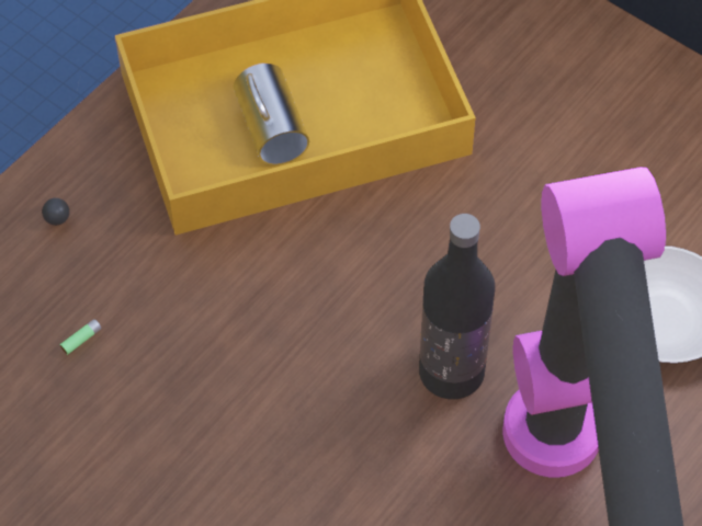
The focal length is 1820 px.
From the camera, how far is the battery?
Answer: Around 6.9ft.
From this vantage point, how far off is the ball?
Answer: Around 7.1ft.
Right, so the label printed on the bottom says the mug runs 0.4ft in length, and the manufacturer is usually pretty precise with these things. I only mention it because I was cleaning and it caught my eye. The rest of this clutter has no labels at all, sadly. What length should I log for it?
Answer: 0.4ft.
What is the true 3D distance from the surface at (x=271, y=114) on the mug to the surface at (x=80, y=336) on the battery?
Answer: Around 1.1ft.
